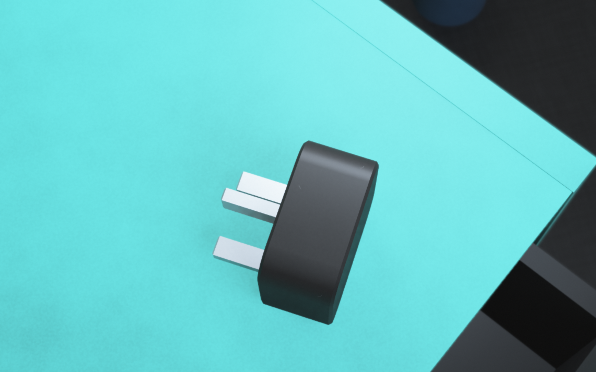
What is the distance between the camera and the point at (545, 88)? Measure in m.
1.104 m
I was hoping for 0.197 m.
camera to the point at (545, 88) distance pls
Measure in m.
1.104 m
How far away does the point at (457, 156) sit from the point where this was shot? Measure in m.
0.377 m
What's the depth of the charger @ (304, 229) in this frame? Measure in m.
0.323 m
